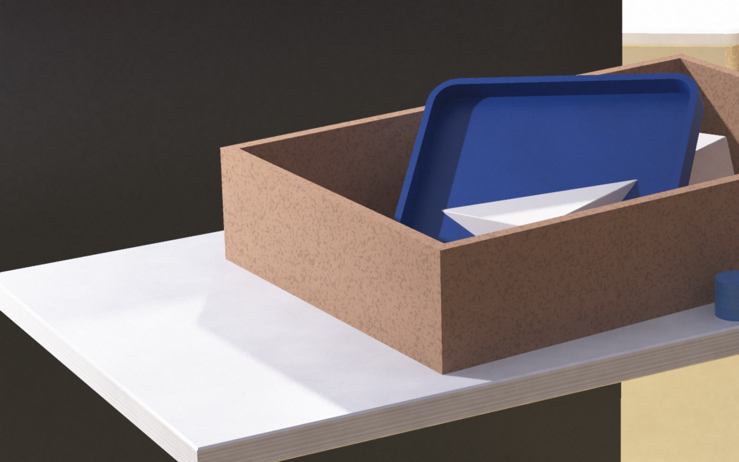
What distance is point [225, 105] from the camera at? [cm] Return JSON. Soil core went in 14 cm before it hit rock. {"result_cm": 308}
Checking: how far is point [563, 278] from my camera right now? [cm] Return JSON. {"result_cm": 247}
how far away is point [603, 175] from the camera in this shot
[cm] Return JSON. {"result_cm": 267}
